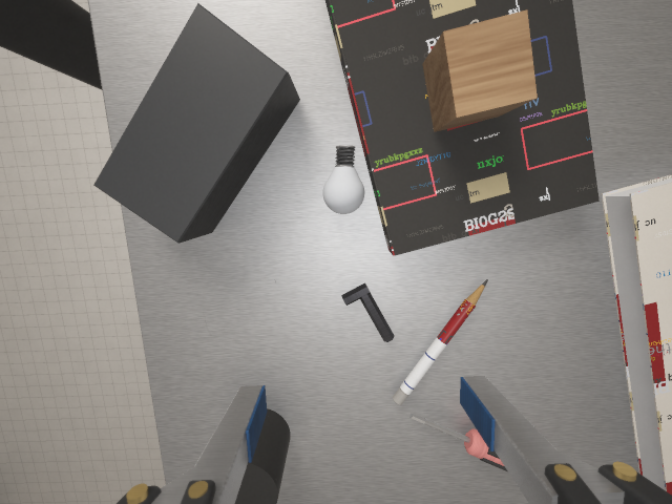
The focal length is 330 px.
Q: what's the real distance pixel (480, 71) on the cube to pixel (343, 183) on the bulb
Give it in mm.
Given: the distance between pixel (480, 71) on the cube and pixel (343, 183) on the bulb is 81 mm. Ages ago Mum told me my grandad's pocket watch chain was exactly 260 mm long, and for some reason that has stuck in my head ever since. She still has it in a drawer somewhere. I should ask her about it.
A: 81 mm
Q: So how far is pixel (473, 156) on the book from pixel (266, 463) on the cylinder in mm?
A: 213 mm
